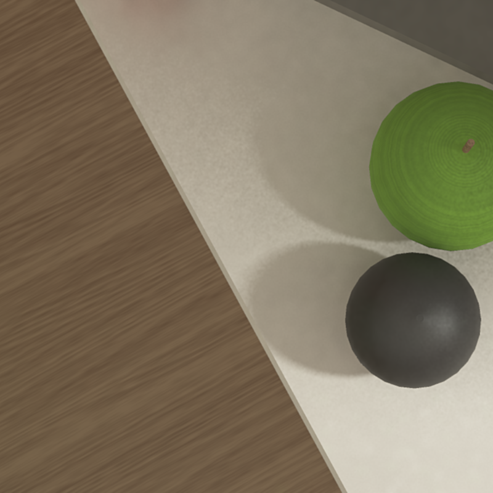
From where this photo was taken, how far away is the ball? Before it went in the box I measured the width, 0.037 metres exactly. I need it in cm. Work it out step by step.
Actual size ≈ 3.7 cm (given)
Opposite edges: (365, 272), (461, 368)
Size in the image = √((461 − 365)² + (368 − 272)²) = 136 px
Focal length ≈ 840 px
Depth = focal length × actual size / size in the image = 840 × 3.7 / 136 = 22.9 cm
